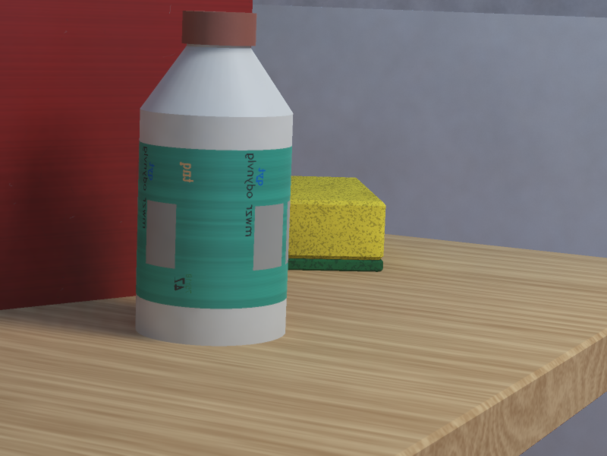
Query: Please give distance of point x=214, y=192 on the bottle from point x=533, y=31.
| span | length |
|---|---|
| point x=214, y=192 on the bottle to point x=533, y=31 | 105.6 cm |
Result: 105.6 cm.
